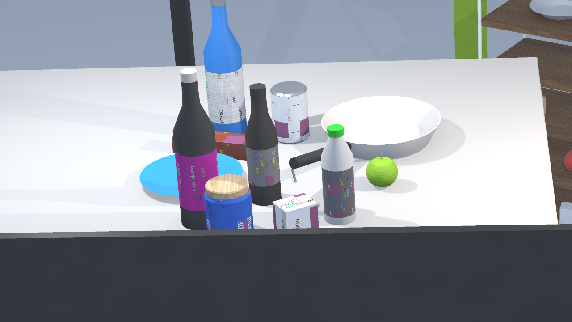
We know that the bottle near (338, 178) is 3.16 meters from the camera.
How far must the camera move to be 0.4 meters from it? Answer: 2.76 meters.
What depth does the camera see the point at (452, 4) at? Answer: 6.42 meters.
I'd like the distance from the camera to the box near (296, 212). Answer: 3.11 meters.
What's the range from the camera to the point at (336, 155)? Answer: 3.15 meters.
